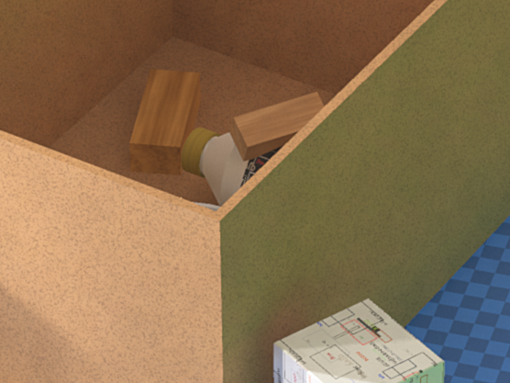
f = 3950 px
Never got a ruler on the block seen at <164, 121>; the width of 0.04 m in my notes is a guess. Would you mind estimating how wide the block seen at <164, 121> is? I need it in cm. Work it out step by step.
Distance from the camera ≈ 259.5 cm
Endpoints: (138, 114), (192, 129)
Apparent size = √((192 - 138)² + (129 - 114)²) = 56 px
True size = distance from the camera × apparent size / focal length = 259.5 × 56 / 3950 = 3.7 cm
